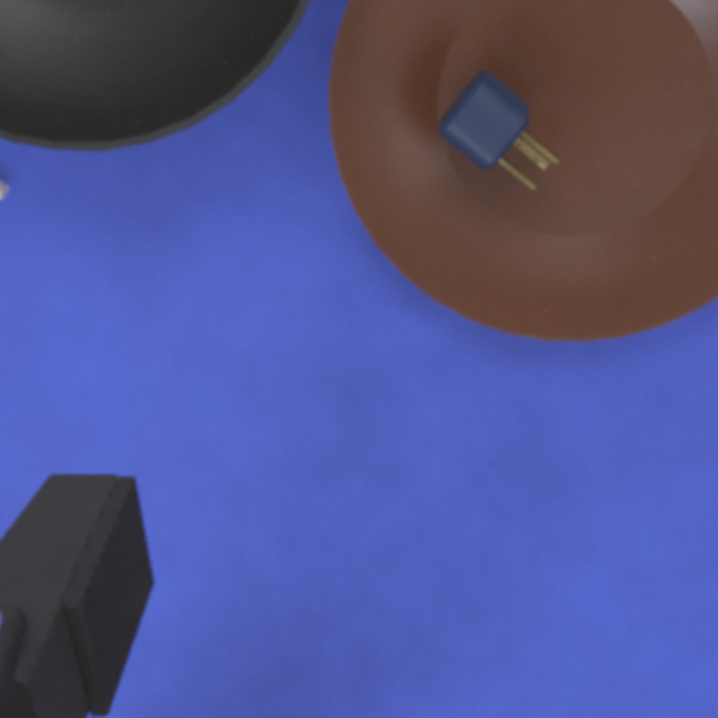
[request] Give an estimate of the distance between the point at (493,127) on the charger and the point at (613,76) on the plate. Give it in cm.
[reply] about 5.6 cm
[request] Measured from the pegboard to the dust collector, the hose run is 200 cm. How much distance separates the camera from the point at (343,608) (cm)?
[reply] about 47.4 cm
